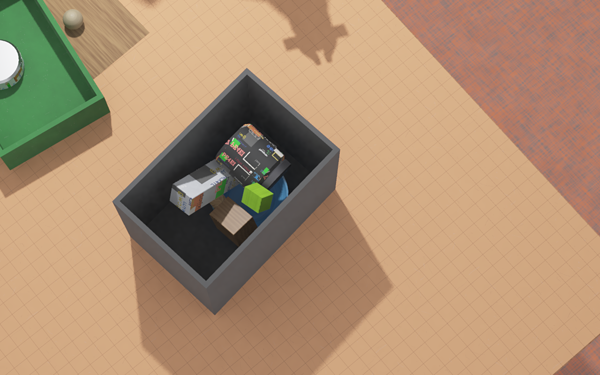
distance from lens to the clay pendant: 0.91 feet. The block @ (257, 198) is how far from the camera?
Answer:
Around 6.3 feet
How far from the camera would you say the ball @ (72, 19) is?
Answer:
Around 7.1 feet
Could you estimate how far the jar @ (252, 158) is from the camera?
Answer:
Around 6.4 feet
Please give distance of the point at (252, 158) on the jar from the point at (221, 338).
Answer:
Around 1 foot
